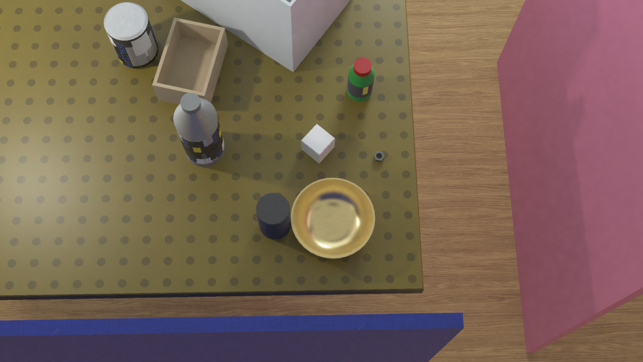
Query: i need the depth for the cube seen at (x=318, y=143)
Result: Approximately 4.6 ft.
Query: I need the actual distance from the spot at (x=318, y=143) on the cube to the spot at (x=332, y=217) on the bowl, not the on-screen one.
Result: I get 0.4 ft.
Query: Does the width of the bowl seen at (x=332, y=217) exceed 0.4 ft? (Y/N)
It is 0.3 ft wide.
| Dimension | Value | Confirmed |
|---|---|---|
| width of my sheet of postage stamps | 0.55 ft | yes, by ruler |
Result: N
